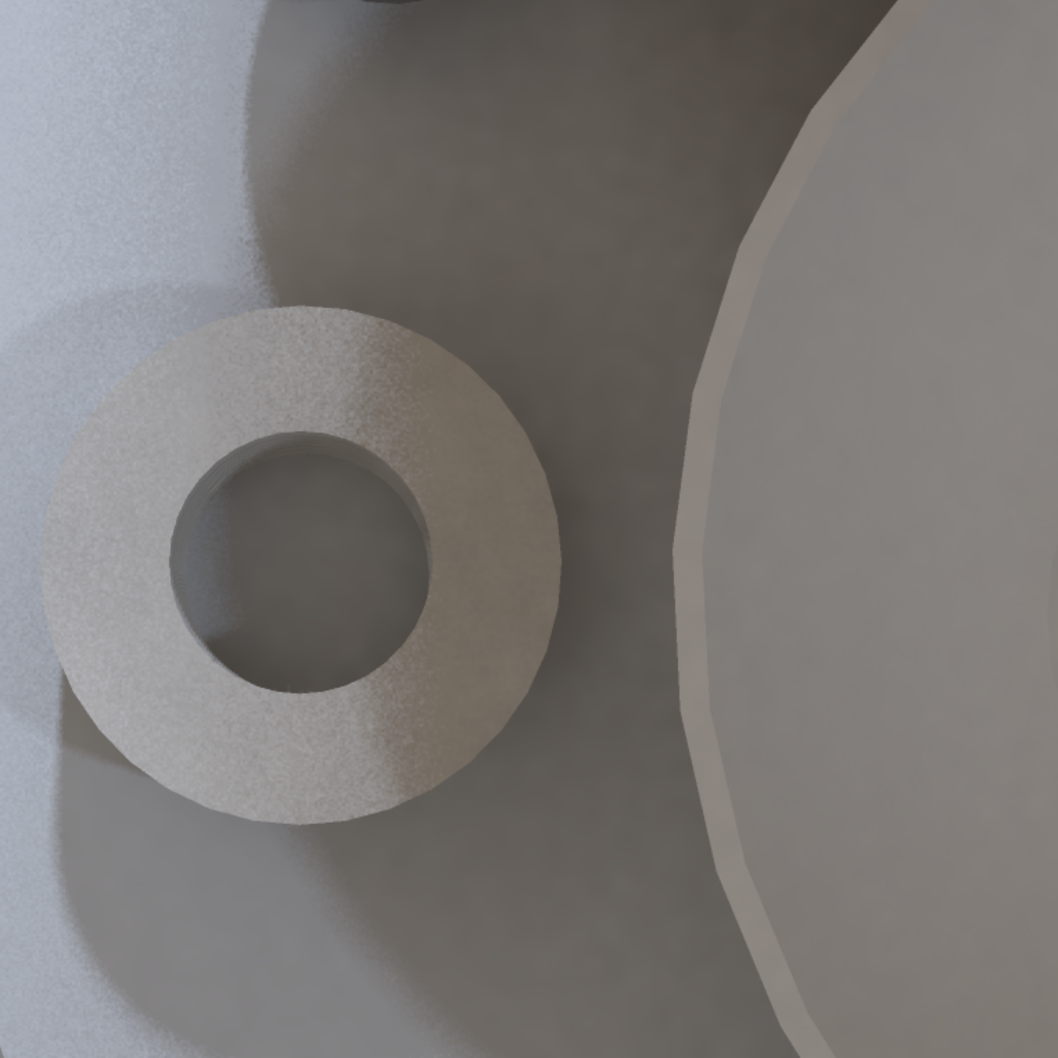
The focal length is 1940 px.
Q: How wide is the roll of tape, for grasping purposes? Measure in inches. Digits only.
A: 2.5
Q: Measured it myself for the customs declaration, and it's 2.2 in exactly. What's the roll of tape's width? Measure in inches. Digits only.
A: 2.2
